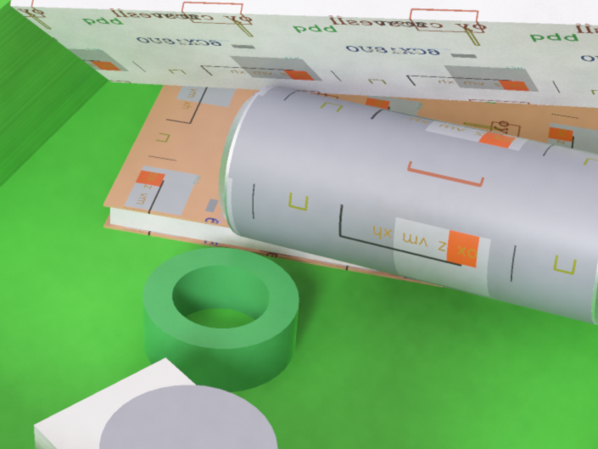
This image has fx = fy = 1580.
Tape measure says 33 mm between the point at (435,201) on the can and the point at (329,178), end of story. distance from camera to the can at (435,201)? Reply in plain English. Measured from the camera, the can at (435,201) is 457 mm away.
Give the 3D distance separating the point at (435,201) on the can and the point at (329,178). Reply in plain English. The straight-line distance between the point at (435,201) on the can and the point at (329,178) is 33 mm.
